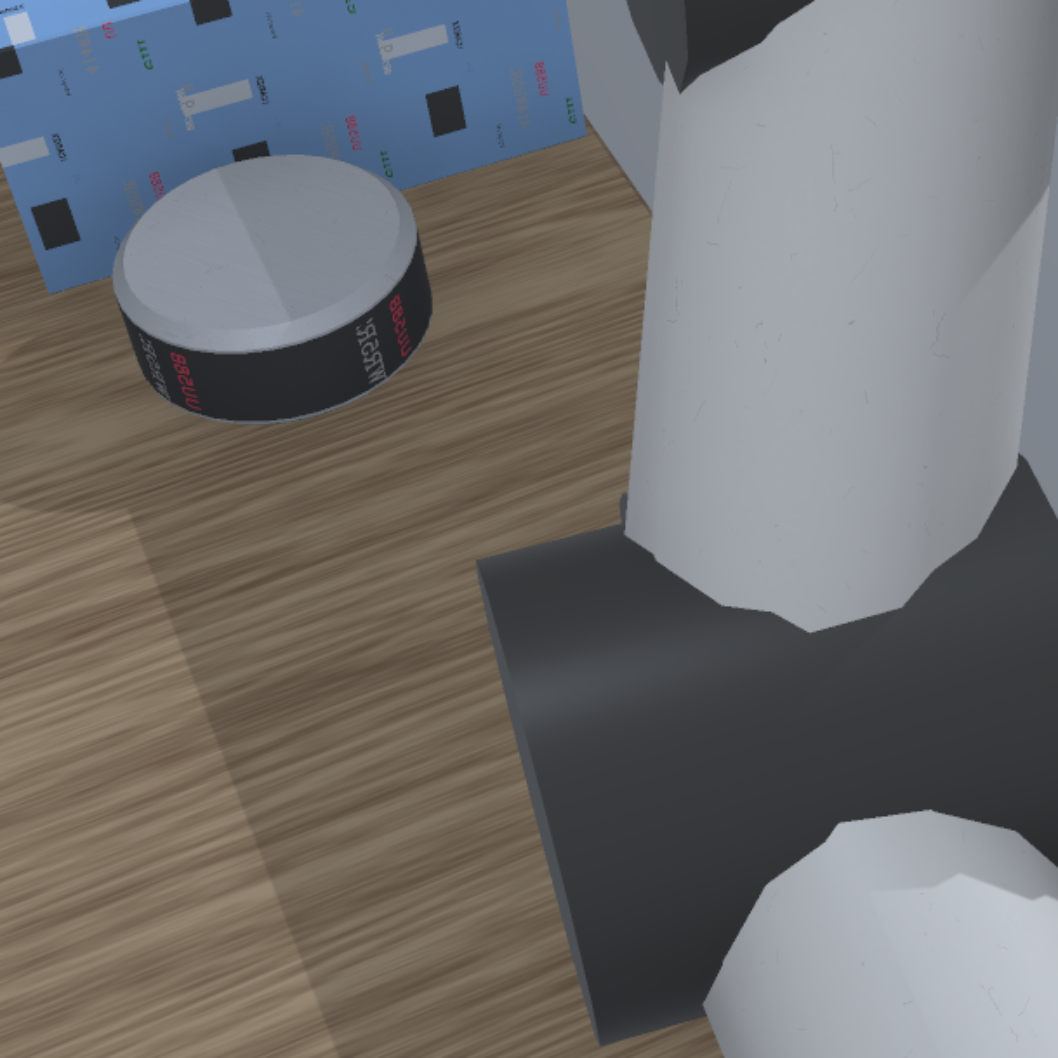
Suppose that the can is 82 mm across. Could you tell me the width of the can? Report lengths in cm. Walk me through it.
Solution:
True size ≈ 8.2 cm, as given
Answer: 8.2 cm
